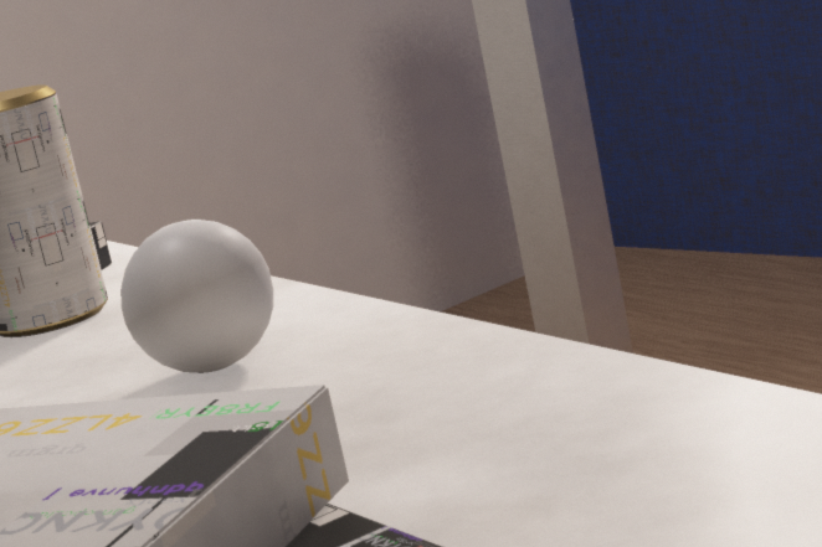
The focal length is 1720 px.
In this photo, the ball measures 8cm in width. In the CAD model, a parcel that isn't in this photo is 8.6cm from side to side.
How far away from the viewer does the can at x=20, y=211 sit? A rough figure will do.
108cm.
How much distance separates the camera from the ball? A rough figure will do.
88cm.
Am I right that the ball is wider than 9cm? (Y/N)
N.
